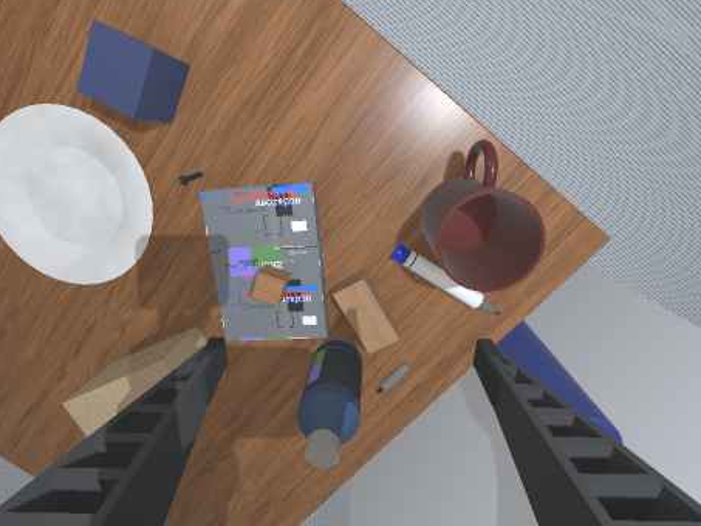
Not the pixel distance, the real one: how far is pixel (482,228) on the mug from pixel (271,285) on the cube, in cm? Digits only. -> 22.7
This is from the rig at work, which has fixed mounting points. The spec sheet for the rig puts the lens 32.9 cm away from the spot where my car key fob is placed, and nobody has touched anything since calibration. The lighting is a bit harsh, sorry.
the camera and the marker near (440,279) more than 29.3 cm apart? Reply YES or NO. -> YES
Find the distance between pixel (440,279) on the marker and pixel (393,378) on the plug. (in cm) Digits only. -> 13.7
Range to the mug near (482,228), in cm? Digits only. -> 39.4
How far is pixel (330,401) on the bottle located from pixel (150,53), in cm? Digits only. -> 34.4
